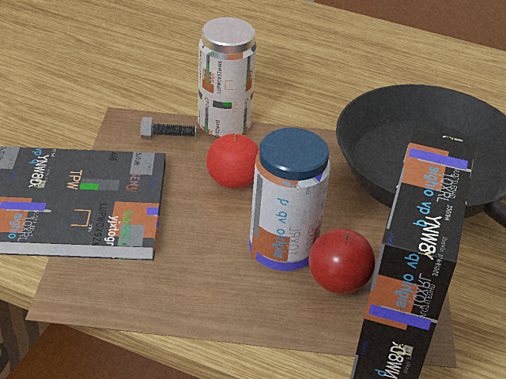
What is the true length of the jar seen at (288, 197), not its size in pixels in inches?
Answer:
6.1
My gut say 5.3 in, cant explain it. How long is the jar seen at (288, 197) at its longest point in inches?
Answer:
6.1
